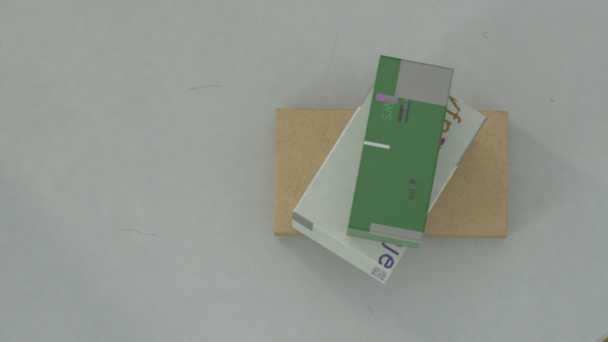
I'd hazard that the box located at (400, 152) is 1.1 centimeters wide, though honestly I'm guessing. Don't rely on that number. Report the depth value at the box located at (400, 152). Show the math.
Actual size ≈ 2.9 cm
Opposite edges: (363, 145), (437, 159)
Size in the image = √((437 − 363)² + (159 − 145)²) = 75 px
Focal length ≈ 2330 px
Depth = focal length × actual size / size in the image = 2330 × 2.9 / 75 = 90.1 cm
